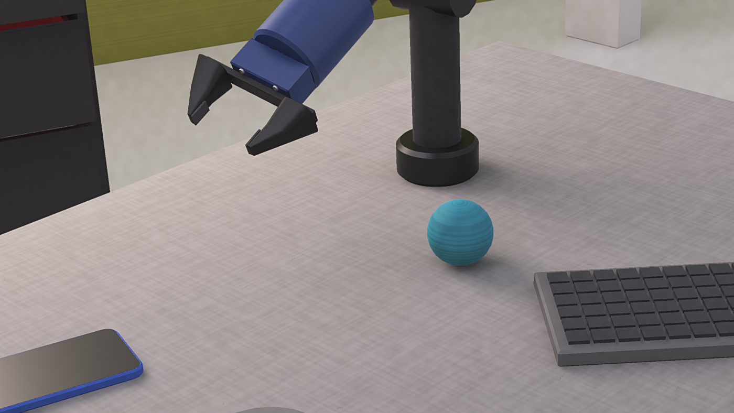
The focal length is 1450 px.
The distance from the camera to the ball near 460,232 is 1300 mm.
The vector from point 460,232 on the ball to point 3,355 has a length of 410 mm.
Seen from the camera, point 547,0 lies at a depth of 4588 mm.
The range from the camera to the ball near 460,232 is 1300 mm.
